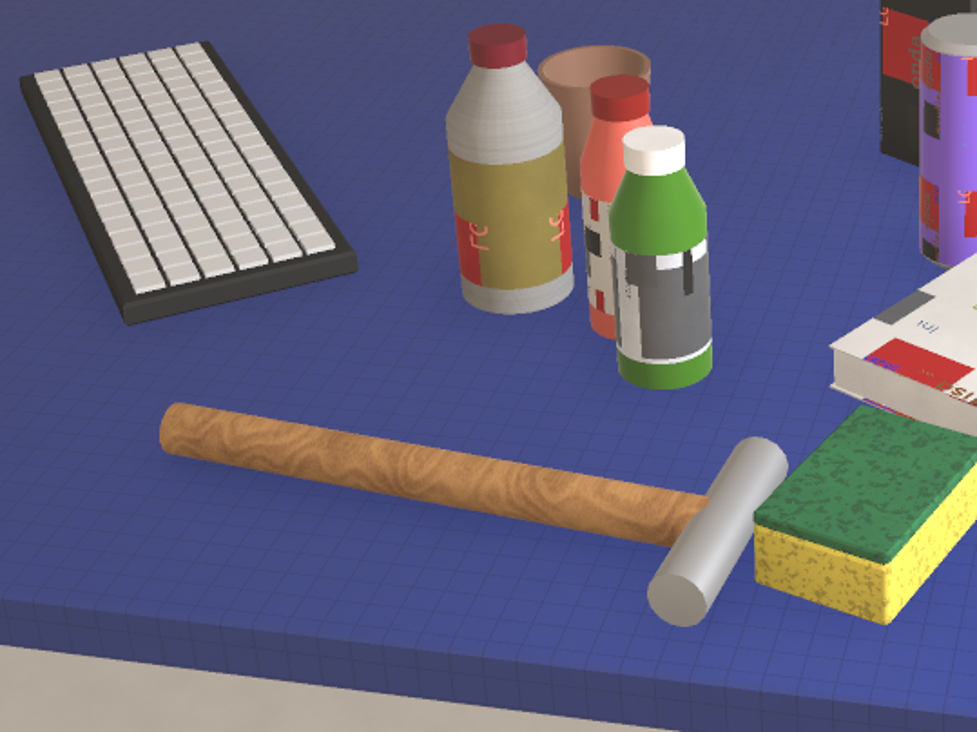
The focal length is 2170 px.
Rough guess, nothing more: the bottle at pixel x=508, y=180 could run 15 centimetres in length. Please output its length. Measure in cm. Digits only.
15.6

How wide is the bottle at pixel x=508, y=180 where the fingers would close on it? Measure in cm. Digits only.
6

